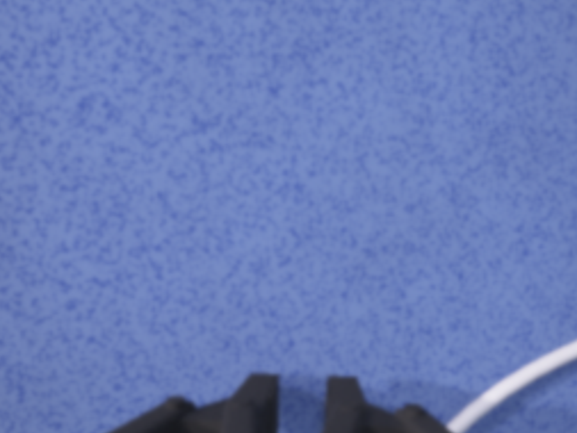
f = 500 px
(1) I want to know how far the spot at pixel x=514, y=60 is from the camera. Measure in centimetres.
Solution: 15 cm
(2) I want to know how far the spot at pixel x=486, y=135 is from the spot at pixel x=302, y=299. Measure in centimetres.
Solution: 7.6 cm
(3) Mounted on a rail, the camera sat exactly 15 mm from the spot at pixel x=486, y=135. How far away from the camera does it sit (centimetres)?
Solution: I think there's been a mix-up: it looks like 15.1 cm, not 15 mm.
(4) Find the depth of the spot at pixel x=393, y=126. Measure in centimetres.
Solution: 14.6 cm
